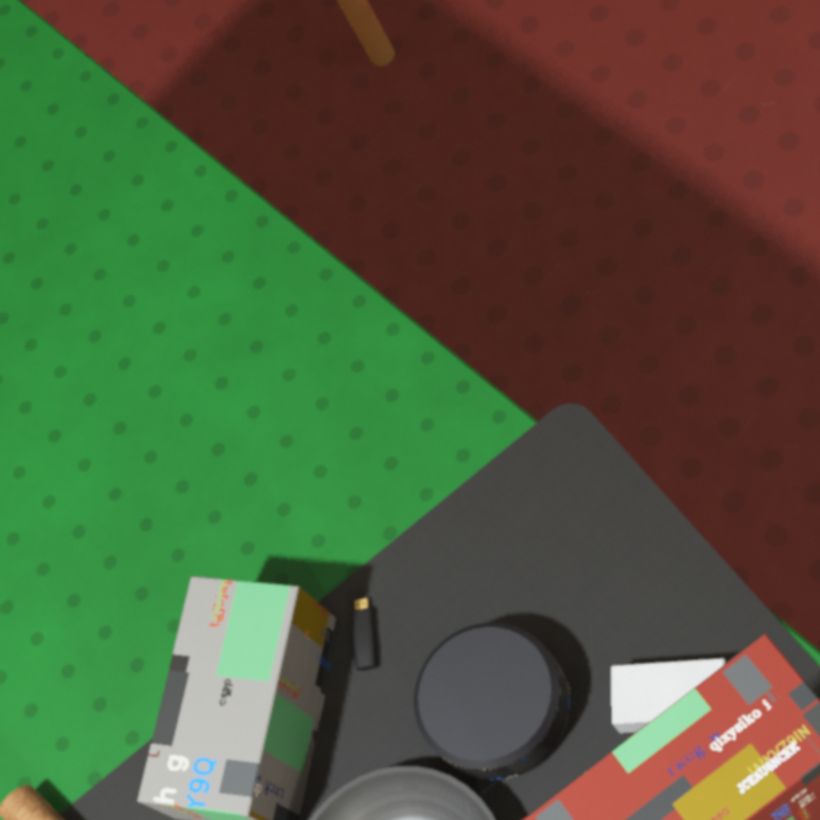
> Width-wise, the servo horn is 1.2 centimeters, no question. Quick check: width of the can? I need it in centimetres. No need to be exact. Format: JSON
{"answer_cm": 9}
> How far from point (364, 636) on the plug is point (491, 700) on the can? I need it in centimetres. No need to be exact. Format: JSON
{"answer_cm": 10}
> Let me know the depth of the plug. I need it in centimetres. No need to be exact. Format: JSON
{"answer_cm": 107}
